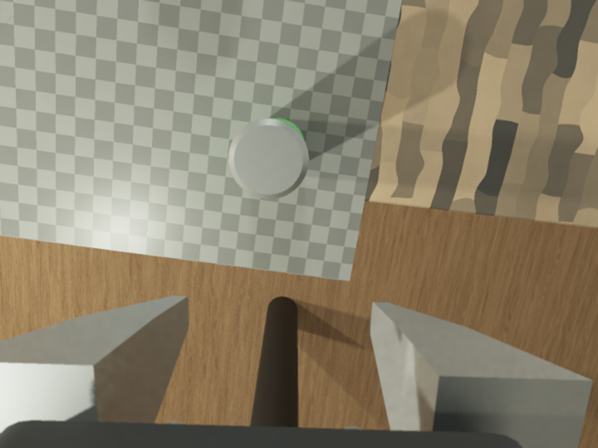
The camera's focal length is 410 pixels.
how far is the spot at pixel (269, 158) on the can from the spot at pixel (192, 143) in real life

approx. 6.2 inches

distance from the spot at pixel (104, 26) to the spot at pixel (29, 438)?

approx. 15.4 inches

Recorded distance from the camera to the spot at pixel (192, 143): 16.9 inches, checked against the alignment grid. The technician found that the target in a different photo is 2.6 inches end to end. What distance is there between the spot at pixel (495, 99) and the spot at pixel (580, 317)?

approx. 48.7 inches

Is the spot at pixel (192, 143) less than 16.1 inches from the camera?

no

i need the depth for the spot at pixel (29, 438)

approx. 3.1 inches

